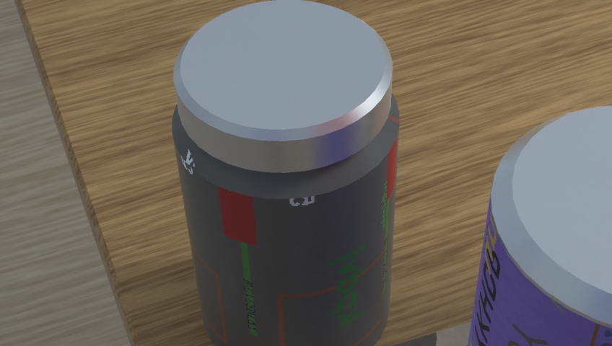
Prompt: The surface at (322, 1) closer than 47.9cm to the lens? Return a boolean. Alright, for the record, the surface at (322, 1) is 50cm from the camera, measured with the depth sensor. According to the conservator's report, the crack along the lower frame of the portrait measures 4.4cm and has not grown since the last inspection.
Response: false

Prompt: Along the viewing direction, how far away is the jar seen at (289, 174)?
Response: 27.6cm

